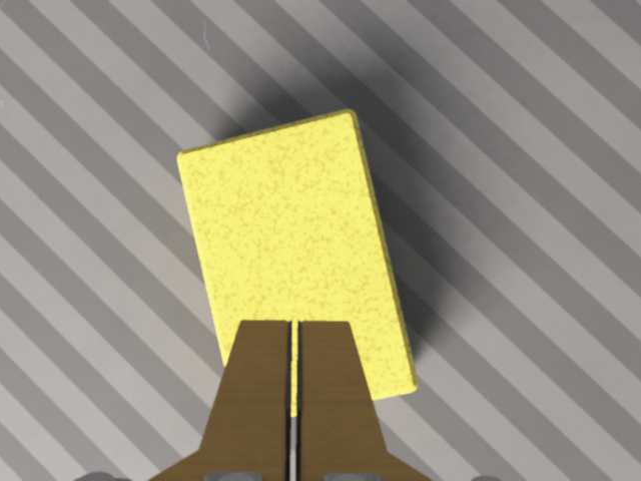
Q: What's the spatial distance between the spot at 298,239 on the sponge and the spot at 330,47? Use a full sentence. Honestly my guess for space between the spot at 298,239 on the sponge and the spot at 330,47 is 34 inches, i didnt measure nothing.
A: The spot at 298,239 on the sponge and the spot at 330,47 are 3.3 inches apart.
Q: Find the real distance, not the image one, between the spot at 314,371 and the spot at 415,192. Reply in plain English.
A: Straight-line distance, the spot at 314,371 to the spot at 415,192: 6.4 inches.
